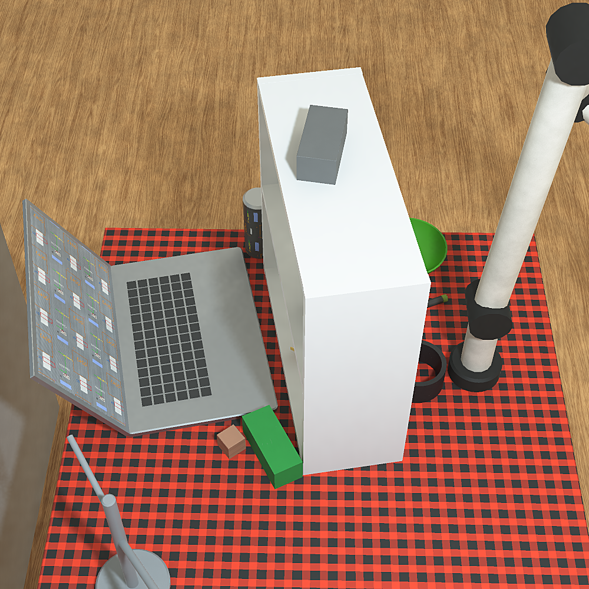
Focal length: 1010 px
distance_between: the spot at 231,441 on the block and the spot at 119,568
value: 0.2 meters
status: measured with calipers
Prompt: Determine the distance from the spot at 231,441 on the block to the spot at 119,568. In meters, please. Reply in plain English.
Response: A straight line from the spot at 231,441 on the block to the spot at 119,568 would be 0.2 meters long.

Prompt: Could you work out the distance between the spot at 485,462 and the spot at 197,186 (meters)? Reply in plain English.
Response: A straight line from the spot at 485,462 to the spot at 197,186 would be 1.21 meters long.

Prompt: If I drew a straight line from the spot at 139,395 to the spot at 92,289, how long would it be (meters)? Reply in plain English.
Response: A straight line from the spot at 139,395 to the spot at 92,289 would be 0.16 meters long.

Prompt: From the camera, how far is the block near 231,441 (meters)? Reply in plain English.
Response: The camera is separated from the block near 231,441 by 1.24 meters.

